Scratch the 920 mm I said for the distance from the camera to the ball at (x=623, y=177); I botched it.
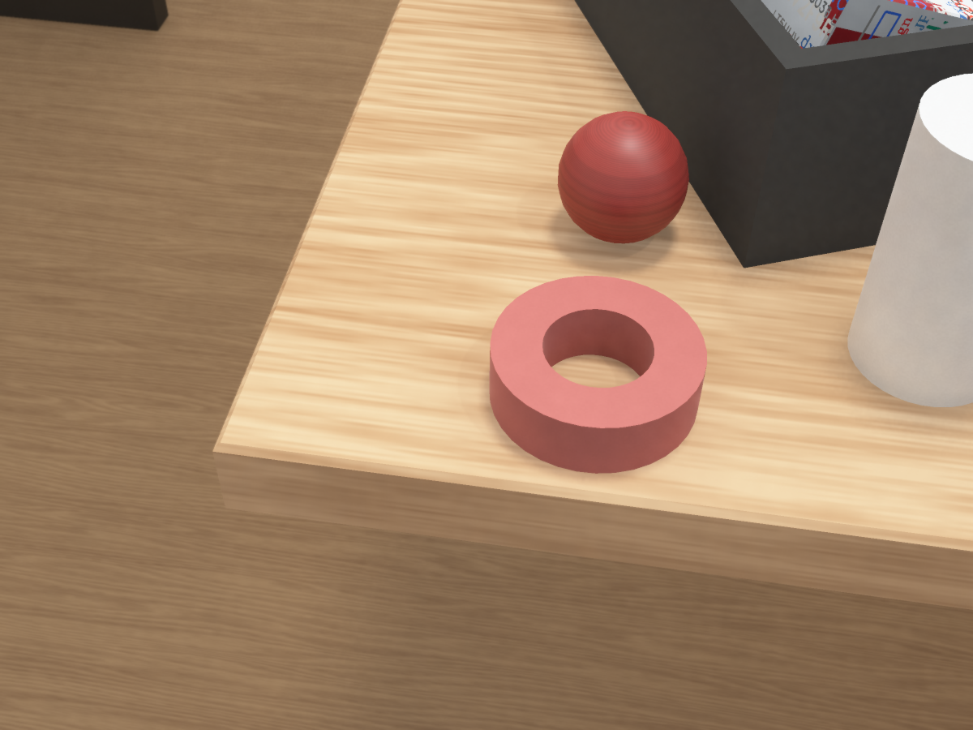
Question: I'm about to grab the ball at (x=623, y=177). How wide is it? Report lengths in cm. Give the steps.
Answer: Depth ≈ 39.1 cm
Edge pixels: (558, 177), (688, 177)
Span in the image = 688 − 558 = 130 px
Focal length ≈ 1220 px
True span = depth × span in the image ÷ focal length = 39.1 × 130 ÷ 1220 = 4.2 cm
